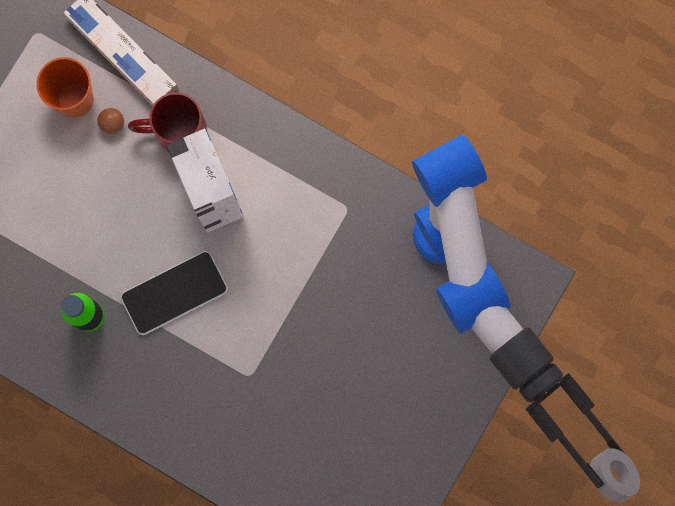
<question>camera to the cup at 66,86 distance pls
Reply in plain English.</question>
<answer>In camera coordinates, the cup at 66,86 has a depth of 7.5 ft.</answer>
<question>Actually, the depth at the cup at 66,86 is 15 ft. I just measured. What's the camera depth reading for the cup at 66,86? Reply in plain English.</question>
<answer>The camera is separated from the cup at 66,86 by 15 ft.</answer>
